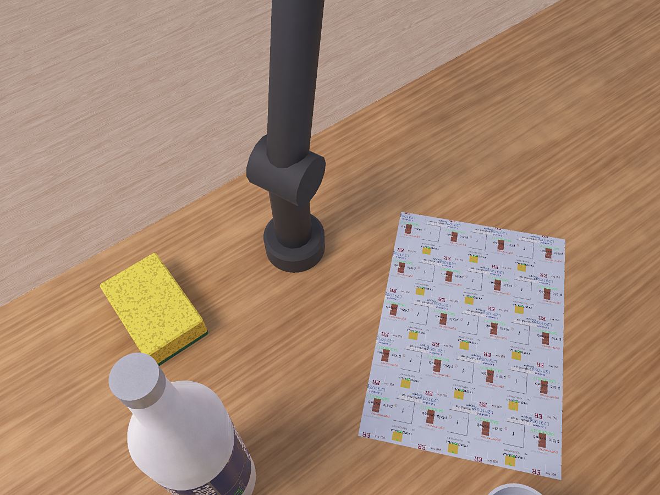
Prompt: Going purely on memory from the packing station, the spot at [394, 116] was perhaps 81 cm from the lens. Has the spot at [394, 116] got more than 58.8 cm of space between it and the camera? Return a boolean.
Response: true

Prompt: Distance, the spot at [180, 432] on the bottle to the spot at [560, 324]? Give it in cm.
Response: 47.1 cm

